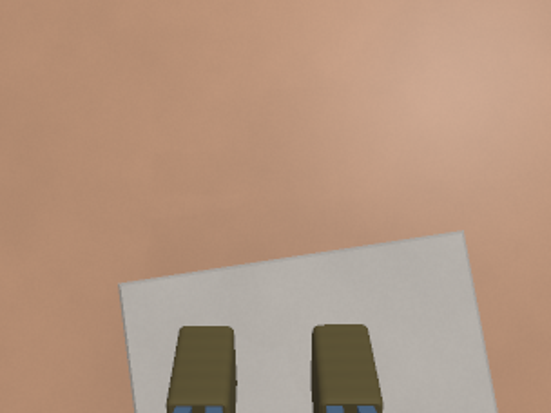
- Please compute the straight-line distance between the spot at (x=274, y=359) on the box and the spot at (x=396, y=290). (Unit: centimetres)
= 3.3
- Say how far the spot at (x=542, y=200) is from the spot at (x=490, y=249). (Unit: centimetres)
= 2.1
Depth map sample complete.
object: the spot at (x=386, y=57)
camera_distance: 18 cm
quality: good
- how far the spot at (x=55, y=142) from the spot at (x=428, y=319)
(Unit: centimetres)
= 11.4
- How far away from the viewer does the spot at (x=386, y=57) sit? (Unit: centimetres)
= 18
